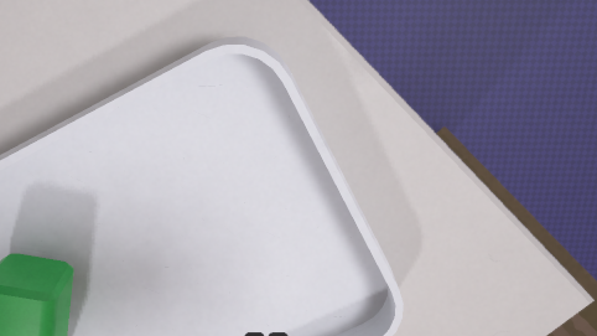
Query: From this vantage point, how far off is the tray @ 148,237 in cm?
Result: About 22.4 centimetres from the camera.
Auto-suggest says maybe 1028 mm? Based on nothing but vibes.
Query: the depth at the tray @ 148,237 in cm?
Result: Close to 22.4 centimetres.
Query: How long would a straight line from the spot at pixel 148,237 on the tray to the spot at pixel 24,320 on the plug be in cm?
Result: 5.1 centimetres or so.
